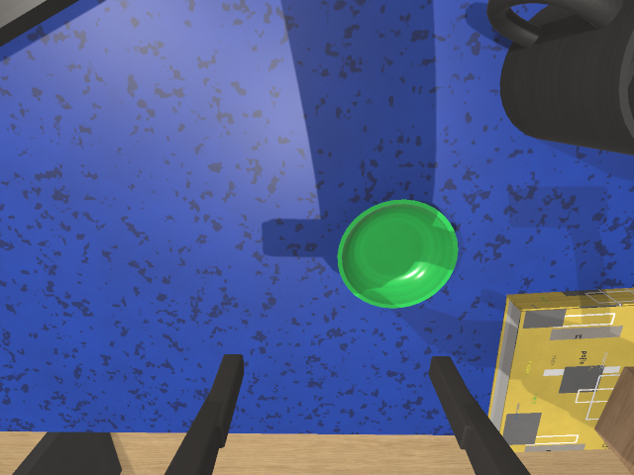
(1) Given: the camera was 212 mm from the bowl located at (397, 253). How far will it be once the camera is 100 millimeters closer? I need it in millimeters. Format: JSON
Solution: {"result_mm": 112}
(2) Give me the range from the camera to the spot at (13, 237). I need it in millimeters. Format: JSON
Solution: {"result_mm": 214}
